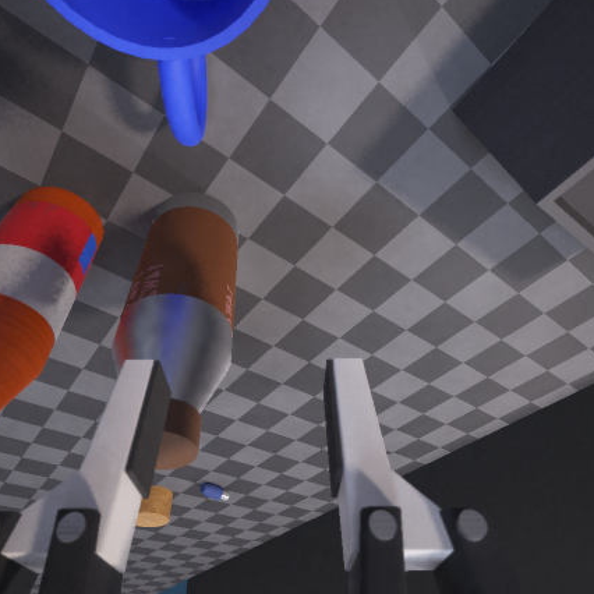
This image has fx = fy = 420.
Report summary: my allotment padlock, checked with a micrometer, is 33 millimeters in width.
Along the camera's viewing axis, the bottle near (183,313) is 162 millimeters out.
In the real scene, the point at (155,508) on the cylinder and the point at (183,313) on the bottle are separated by 403 millimeters, point to point.
